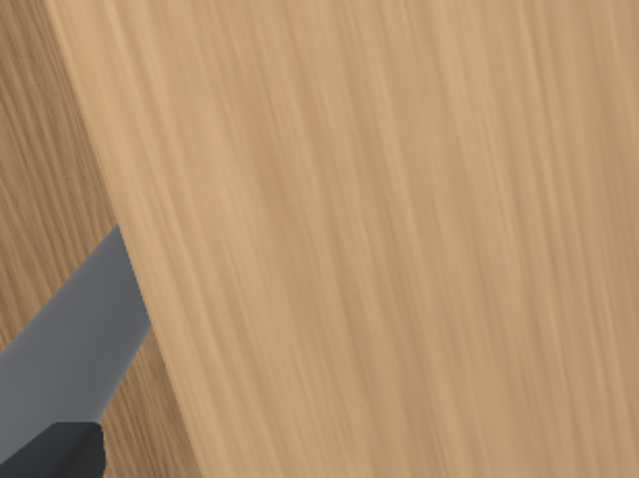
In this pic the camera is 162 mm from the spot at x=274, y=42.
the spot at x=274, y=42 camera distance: 162 mm
